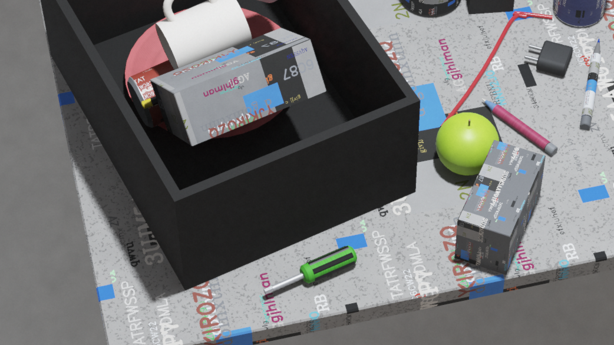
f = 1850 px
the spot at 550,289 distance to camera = 302 centimetres
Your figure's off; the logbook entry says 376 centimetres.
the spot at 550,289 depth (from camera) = 376 centimetres
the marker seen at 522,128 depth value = 277 centimetres
